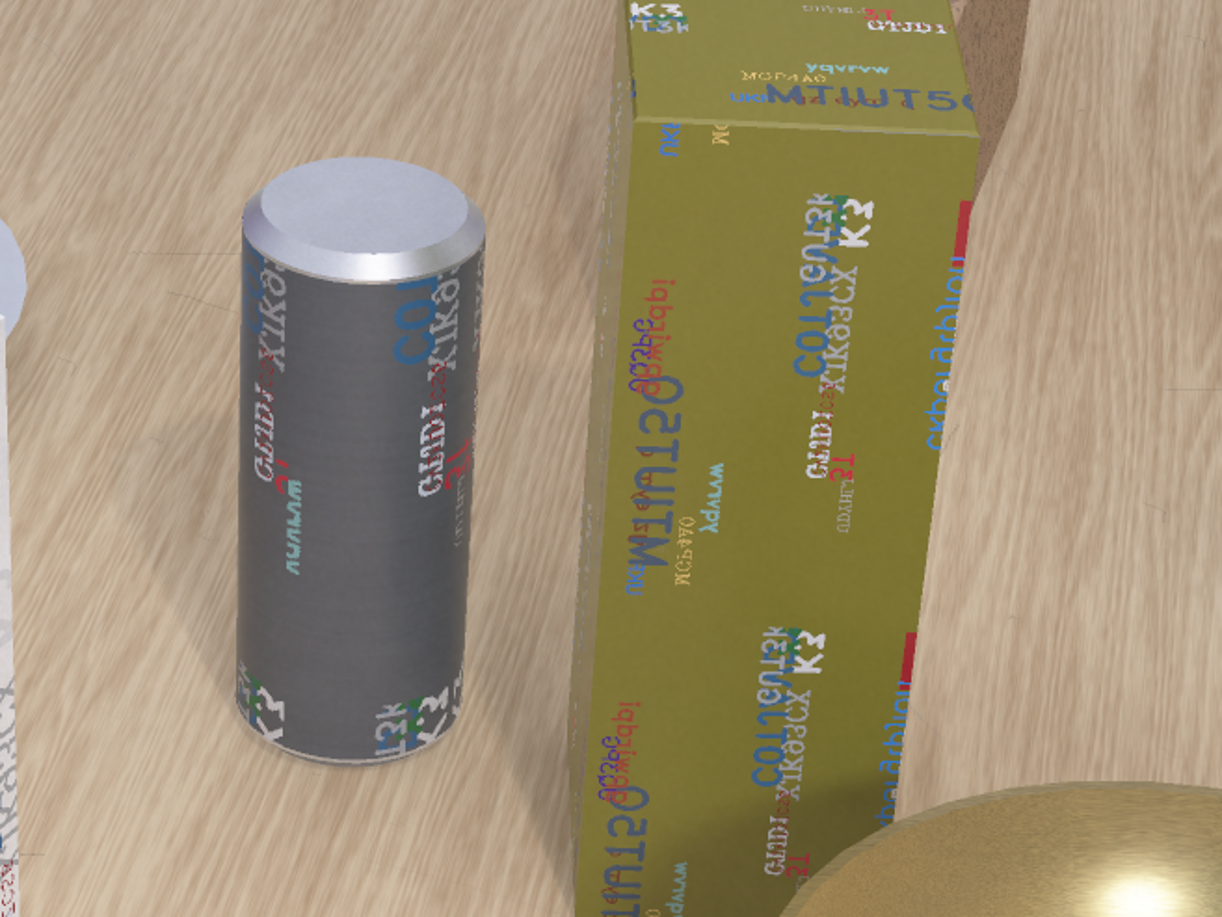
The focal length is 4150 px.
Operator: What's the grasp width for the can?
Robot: 5.2 cm
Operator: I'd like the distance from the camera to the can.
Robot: 90.8 cm
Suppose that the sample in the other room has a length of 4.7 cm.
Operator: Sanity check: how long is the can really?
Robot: 13.9 cm
